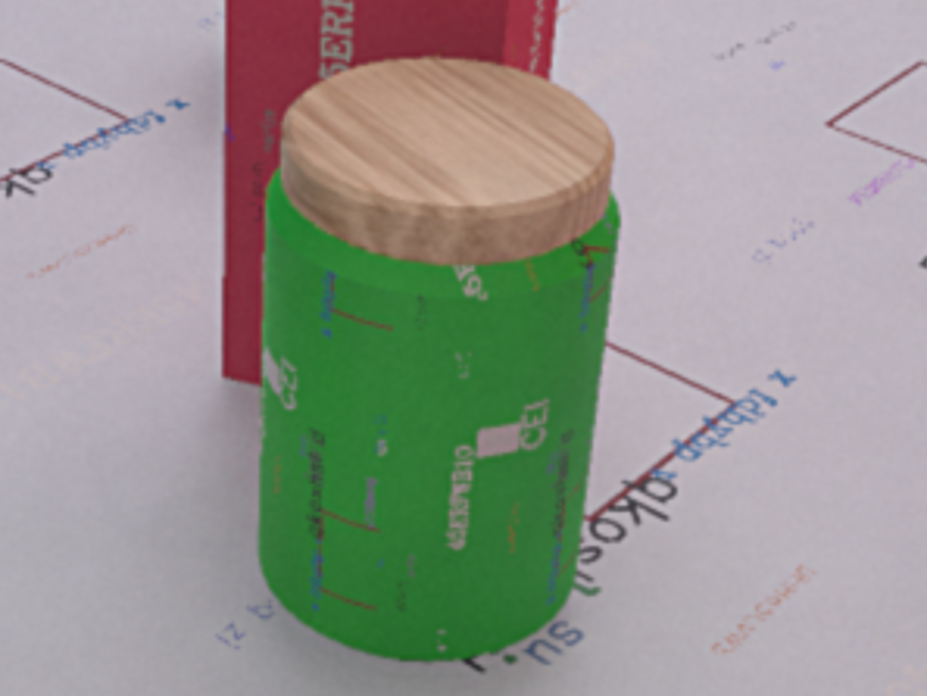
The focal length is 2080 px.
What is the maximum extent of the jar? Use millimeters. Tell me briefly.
around 144 mm

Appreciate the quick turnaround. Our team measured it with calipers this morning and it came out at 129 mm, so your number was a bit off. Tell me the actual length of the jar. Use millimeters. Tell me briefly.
It's 129 mm, as stated.

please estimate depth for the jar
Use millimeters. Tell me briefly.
The camera is 409 mm from the jar.

